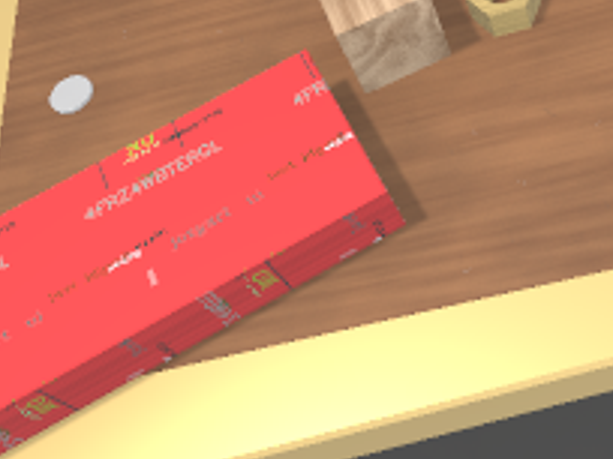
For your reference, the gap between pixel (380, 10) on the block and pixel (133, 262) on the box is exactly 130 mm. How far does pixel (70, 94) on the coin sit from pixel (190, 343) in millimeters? 146 mm
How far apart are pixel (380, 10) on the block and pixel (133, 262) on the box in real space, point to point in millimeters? 130 mm
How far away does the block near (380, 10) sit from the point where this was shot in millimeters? 358 mm
